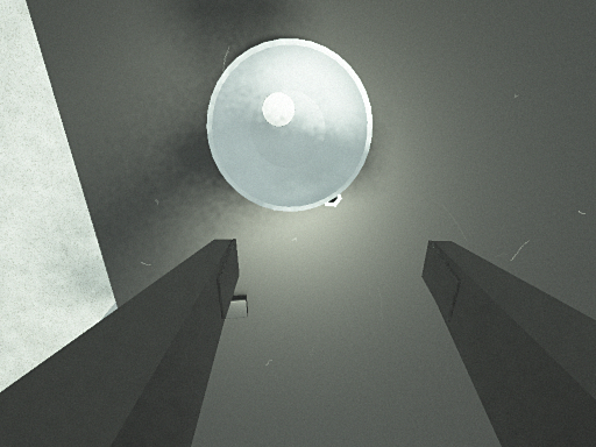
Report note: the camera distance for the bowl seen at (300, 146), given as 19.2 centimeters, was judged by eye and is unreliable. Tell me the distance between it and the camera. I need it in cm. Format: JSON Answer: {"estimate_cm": 23.1}
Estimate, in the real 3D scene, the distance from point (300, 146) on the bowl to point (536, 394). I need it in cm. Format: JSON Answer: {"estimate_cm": 19.4}
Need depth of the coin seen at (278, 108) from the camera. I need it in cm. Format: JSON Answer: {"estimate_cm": 22}
